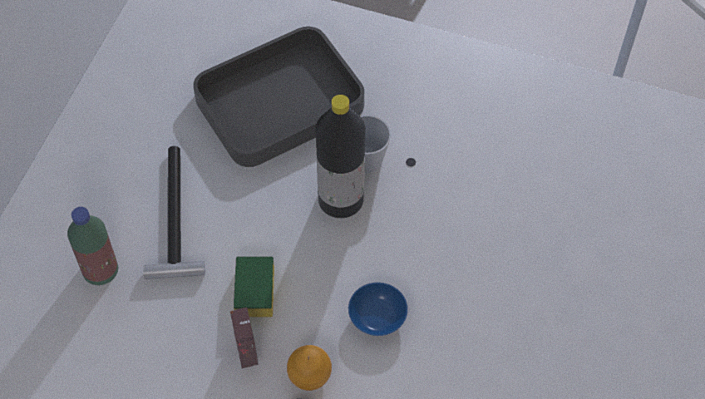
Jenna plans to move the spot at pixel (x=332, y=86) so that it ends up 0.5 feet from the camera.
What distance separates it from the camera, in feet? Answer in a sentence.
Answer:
Along the camera's viewing axis, the spot at pixel (x=332, y=86) is 7.9 feet out.
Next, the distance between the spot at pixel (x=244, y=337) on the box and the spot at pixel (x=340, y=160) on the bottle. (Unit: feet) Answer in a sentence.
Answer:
The straight-line distance between the spot at pixel (x=244, y=337) on the box and the spot at pixel (x=340, y=160) on the bottle is 1.2 feet.
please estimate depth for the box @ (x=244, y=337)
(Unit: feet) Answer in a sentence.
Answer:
Relative to the camera, the box @ (x=244, y=337) sits at a depth of 6.6 feet.
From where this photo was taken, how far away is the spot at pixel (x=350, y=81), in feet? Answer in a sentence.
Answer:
The scene depth at the spot at pixel (x=350, y=81) is 7.9 feet.
